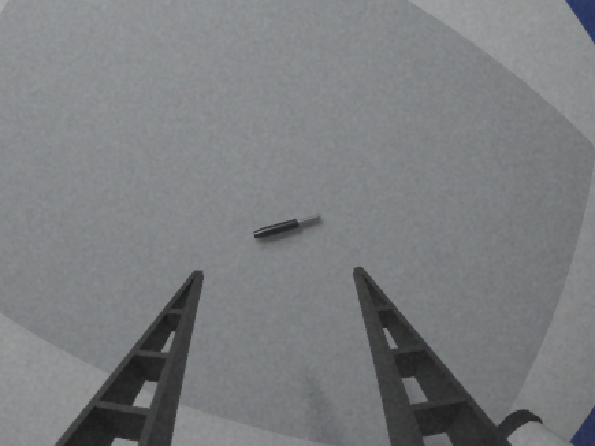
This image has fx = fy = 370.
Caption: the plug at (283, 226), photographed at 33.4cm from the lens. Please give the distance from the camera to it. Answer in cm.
33.4 centimeters
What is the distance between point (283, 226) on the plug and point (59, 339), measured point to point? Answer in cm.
around 25.3 centimeters
